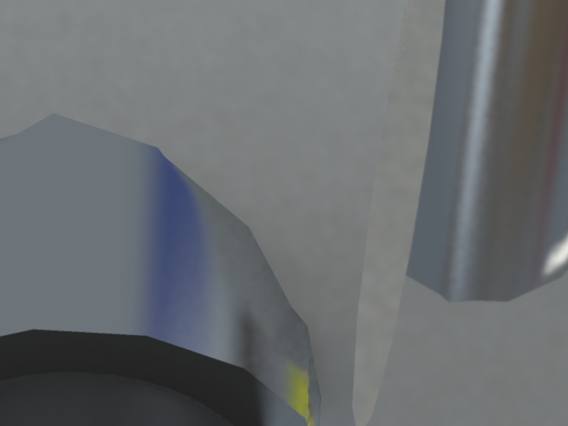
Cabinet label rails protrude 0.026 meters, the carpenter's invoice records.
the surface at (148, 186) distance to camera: 0.369 meters
